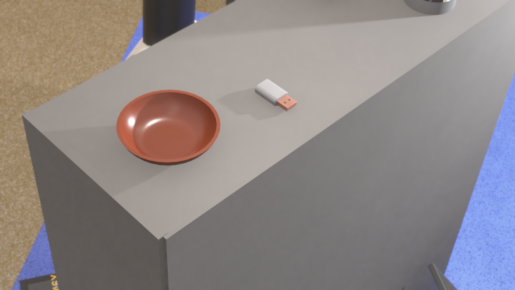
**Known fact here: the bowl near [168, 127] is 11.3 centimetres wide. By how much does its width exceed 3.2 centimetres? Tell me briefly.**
That would be 8.1 centimetres.

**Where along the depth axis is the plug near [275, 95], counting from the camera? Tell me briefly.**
99.8 centimetres from the camera.

